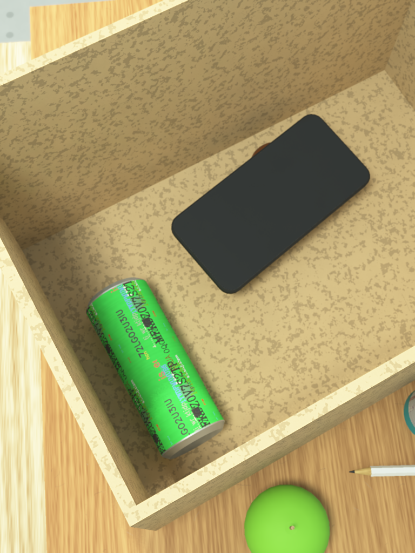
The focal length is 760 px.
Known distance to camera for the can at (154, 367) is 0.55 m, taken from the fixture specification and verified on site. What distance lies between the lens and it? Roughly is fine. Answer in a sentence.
The stated value is 0.55 m.
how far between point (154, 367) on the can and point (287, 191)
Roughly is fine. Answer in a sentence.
It comes to 0.18 m.
